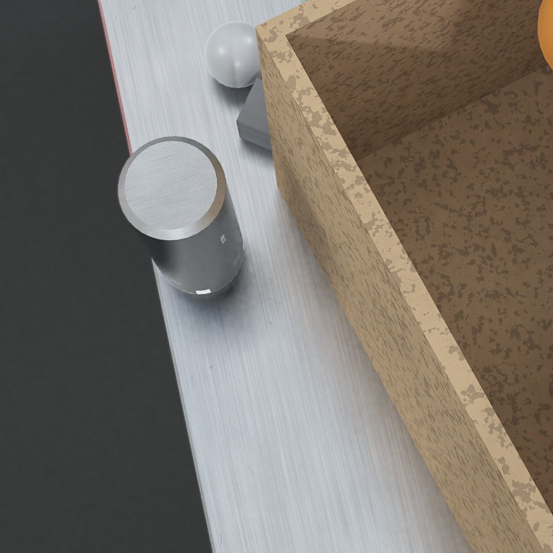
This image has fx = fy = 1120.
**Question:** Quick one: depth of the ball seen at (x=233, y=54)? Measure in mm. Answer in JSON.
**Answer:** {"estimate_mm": 659}

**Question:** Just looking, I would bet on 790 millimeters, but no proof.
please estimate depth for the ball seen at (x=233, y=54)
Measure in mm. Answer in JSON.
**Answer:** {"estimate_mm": 659}

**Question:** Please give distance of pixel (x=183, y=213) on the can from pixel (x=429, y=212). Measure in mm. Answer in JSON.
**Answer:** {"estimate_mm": 189}

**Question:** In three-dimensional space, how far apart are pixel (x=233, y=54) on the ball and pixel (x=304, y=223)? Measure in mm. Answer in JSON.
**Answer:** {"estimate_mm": 111}

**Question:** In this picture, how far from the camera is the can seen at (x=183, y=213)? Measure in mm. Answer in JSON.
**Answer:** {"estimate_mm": 538}

